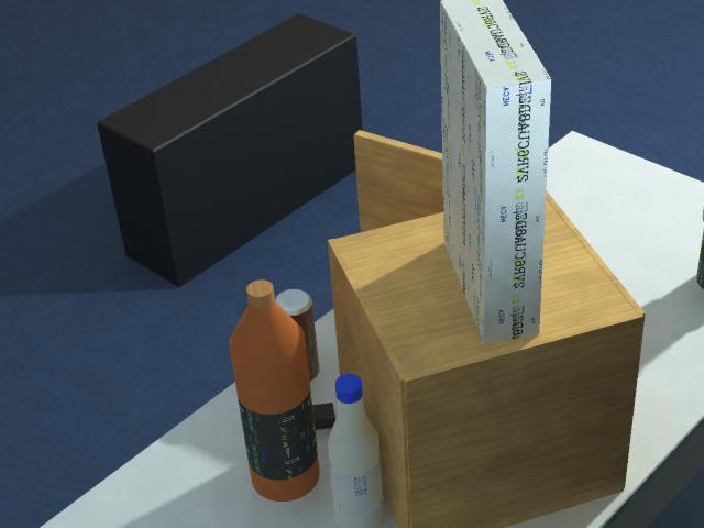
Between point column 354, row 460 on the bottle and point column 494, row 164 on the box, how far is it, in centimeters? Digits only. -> 41.1
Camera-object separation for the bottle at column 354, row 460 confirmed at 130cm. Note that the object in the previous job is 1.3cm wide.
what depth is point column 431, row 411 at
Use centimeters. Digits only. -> 122.9
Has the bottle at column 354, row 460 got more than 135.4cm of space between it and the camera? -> no
